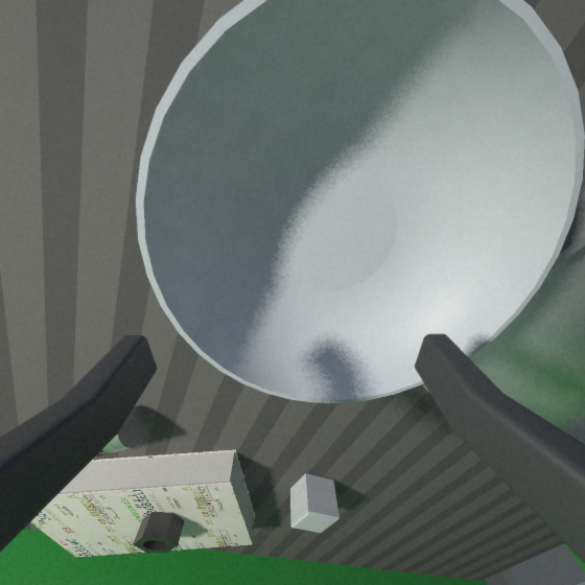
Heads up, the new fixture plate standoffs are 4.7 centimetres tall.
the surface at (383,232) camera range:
15.7 centimetres.
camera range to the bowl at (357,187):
14.4 centimetres.
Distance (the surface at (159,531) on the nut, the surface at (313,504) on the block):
15.9 centimetres.
